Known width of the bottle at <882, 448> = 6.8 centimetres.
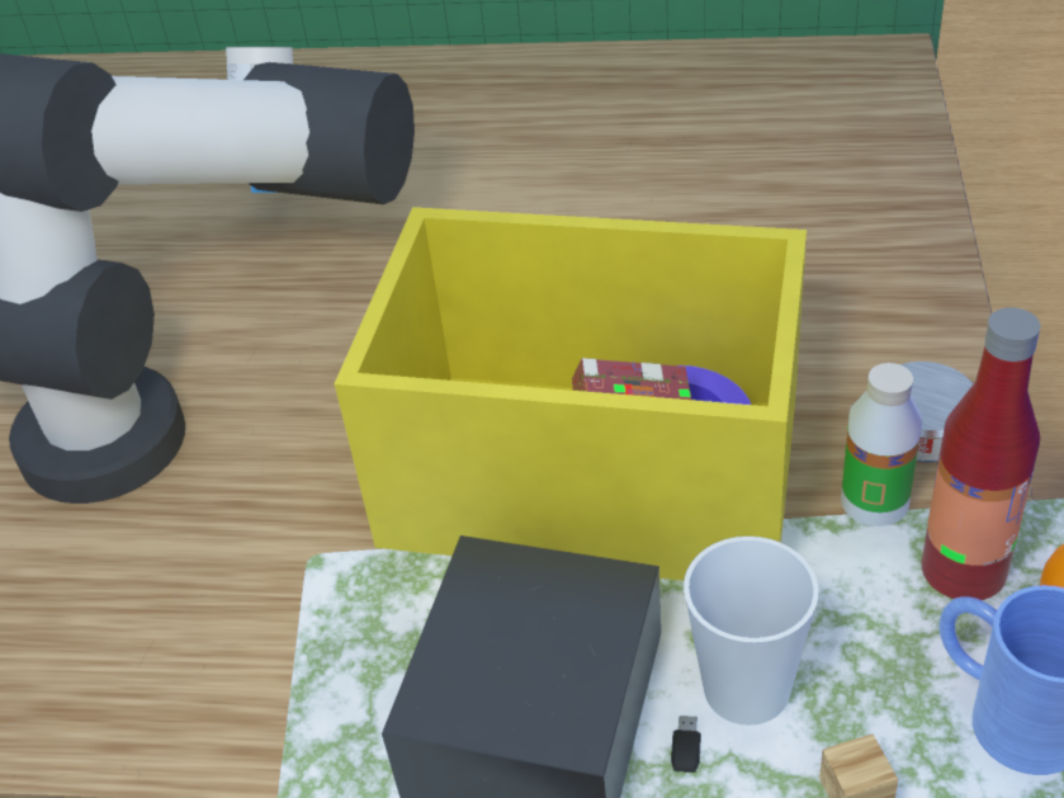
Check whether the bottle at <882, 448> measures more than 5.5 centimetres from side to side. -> yes
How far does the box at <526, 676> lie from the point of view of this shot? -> Depth: 119.8 centimetres.
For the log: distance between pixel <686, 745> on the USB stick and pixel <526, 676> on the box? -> I get 16.6 centimetres.
